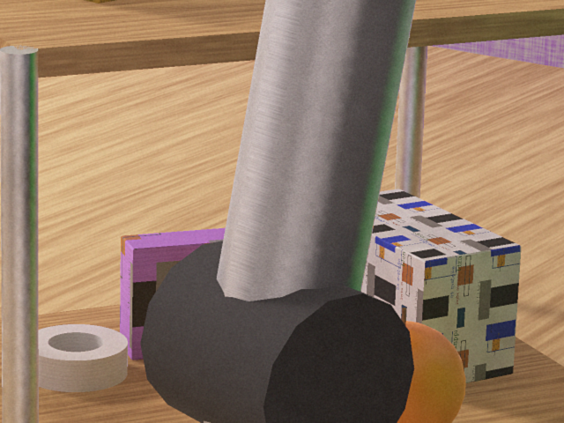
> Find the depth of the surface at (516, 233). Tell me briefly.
Along the camera's viewing axis, the surface at (516, 233) is 161.5 cm out.
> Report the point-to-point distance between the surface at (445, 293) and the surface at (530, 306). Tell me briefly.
The surface at (445, 293) and the surface at (530, 306) are 21.2 cm apart.
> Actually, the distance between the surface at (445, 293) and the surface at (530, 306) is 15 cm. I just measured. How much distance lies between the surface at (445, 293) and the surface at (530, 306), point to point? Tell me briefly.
The surface at (445, 293) and the surface at (530, 306) are 15 cm apart.
